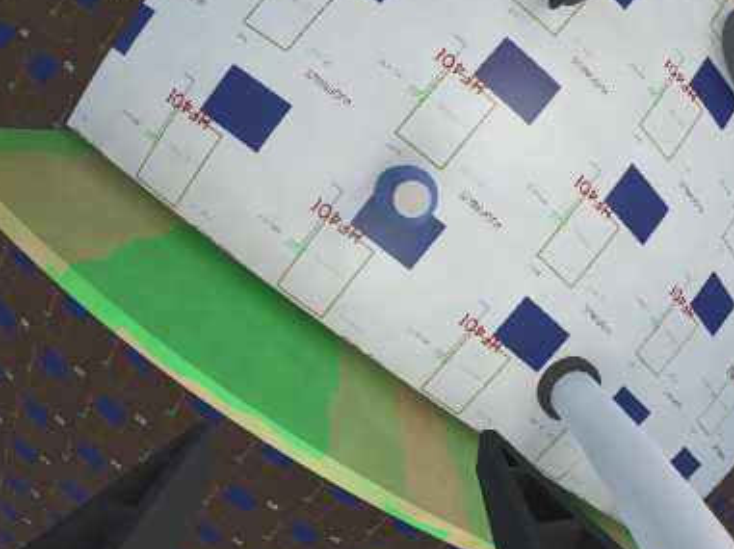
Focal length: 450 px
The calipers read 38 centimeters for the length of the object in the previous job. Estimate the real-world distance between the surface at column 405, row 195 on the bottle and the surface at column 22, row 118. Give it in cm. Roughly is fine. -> 166 centimeters
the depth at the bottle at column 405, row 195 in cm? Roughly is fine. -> 35 centimeters
